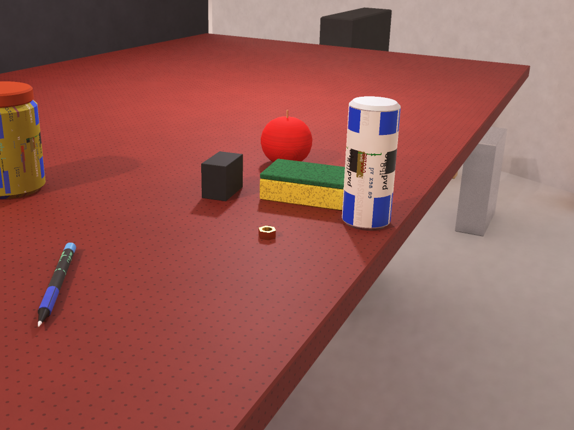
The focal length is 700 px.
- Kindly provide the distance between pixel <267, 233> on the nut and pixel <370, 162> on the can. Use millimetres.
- approx. 127 mm
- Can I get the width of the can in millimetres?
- approx. 51 mm
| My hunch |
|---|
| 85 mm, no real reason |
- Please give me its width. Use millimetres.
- approx. 51 mm
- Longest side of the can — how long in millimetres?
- approx. 139 mm
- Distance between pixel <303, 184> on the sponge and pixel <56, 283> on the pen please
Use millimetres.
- approx. 307 mm
